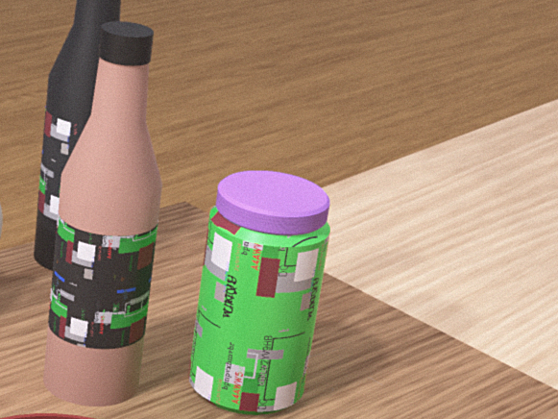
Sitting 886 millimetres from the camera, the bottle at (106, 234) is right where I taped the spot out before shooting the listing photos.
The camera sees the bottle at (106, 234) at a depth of 886 millimetres.
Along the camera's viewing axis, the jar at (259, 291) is 908 millimetres out.
